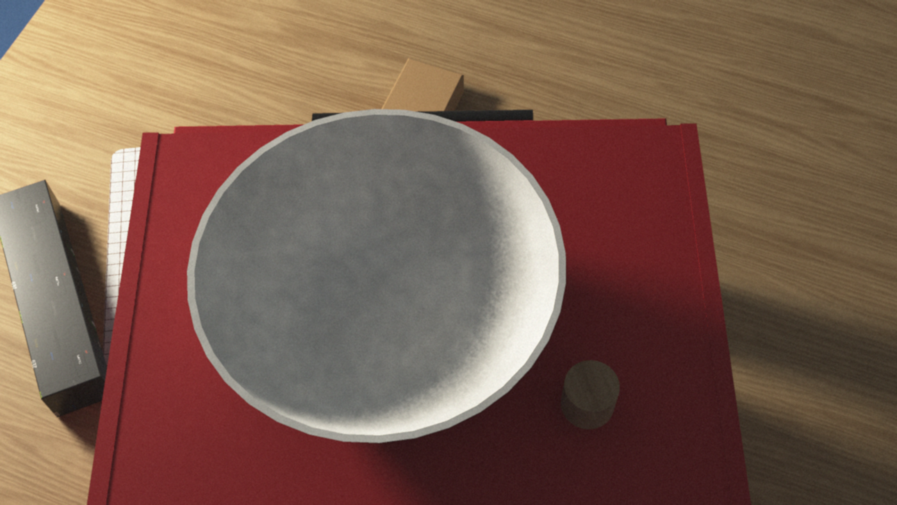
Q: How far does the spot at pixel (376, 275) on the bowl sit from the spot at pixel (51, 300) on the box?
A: 38 centimetres.
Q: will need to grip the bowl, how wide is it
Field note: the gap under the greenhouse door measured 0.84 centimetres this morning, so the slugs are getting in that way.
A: 15 centimetres.
